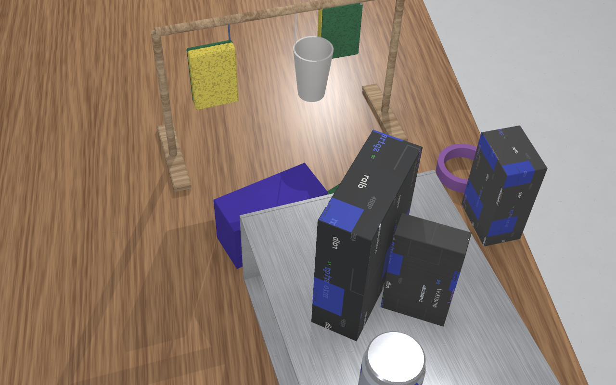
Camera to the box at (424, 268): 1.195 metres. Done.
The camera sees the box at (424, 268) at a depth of 1.195 metres.
